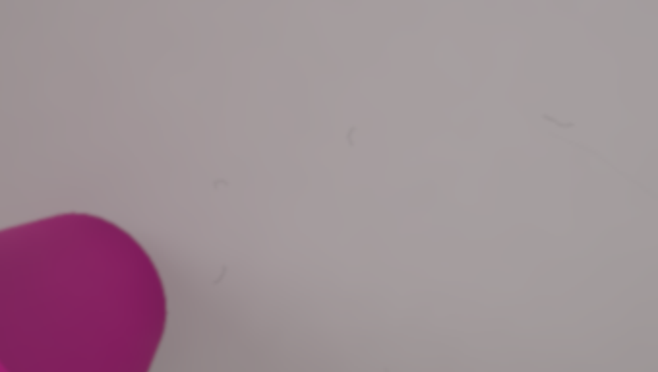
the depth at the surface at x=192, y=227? 21.5 centimetres.
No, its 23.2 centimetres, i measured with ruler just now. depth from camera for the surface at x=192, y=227 23.2 centimetres.
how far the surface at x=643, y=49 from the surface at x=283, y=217 13.2 centimetres.
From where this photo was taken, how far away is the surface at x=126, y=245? 22.4 centimetres.
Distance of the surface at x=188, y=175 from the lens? 22.8 centimetres.
